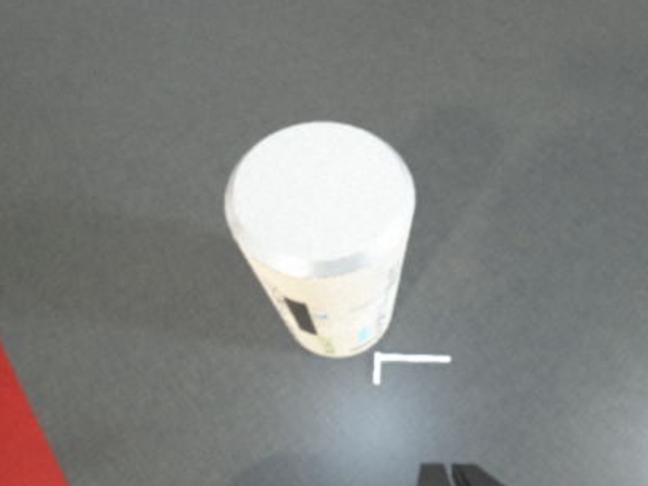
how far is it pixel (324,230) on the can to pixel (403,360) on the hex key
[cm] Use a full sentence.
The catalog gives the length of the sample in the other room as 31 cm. Going straight from pixel (324,230) on the can to pixel (403,360) on the hex key covers 12.5 cm.
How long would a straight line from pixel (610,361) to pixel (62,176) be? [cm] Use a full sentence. The straight-line distance between pixel (610,361) and pixel (62,176) is 39.2 cm.
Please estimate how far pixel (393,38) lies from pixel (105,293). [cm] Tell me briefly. Straight-line distance, pixel (393,38) to pixel (105,293): 31.8 cm.
